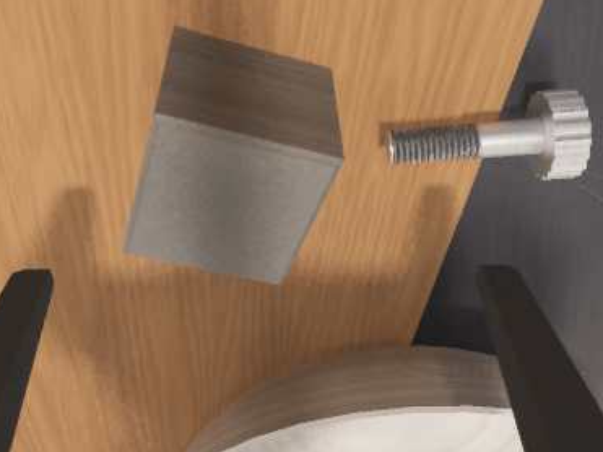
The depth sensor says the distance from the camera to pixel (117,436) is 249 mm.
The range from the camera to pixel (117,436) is 249 mm.
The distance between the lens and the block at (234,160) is 112 mm.
